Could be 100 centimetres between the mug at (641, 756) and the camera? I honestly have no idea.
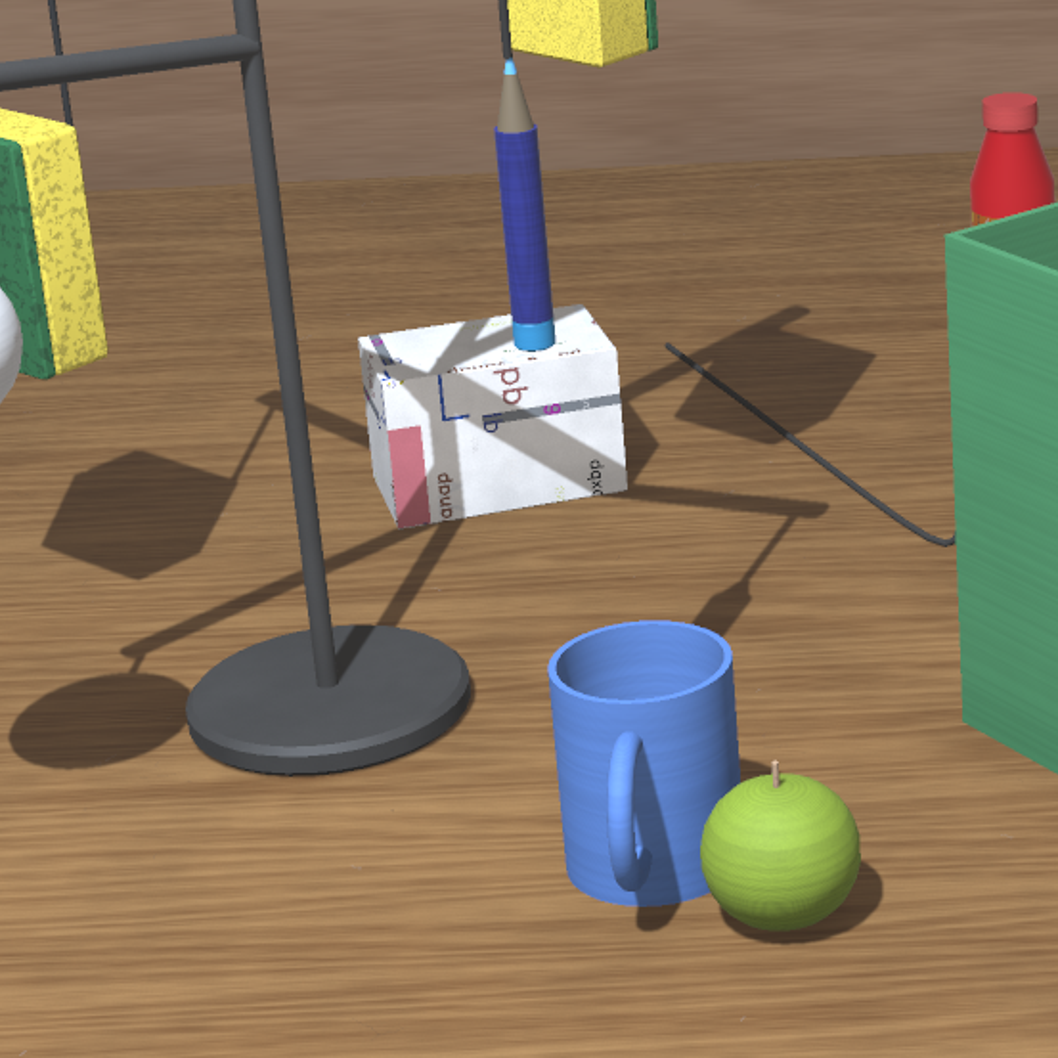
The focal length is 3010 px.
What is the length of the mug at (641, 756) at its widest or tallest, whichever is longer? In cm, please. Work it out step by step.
Distance ≈ 117.3 cm
Opposite edges: (636, 622), (661, 904)
Size in the image = √((661 − 636)² + (904 − 622)²) = 283 px
Actual size = distance × size in the image / focal length = 117.3 × 283 / 3010 = 11.0 cm
